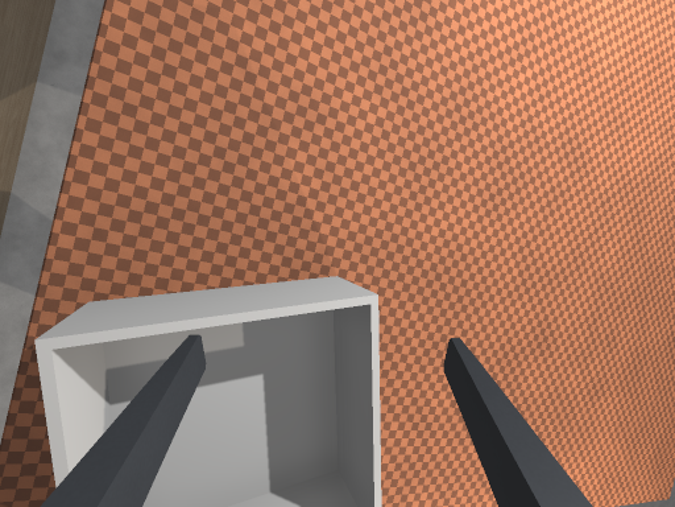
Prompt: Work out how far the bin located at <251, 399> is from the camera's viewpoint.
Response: 30.6 centimeters

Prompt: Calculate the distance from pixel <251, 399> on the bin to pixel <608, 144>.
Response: 57.2 centimeters

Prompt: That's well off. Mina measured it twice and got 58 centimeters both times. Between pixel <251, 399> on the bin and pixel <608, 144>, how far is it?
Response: 58 centimeters

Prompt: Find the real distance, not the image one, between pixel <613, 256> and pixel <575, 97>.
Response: 24.8 centimeters

